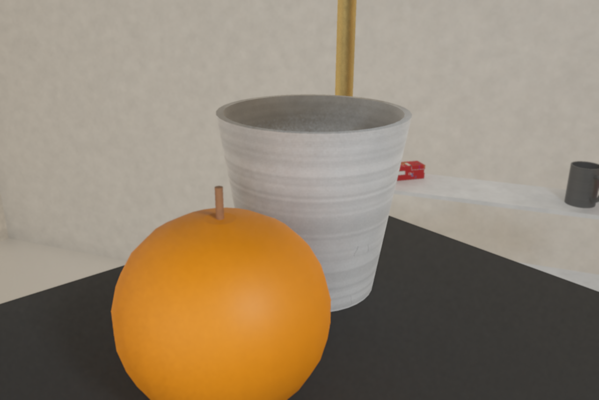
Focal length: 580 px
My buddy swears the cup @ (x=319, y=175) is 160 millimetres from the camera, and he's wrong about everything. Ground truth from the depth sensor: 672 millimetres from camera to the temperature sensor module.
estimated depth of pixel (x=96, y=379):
207 millimetres
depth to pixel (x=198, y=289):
158 millimetres
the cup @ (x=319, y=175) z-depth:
218 millimetres
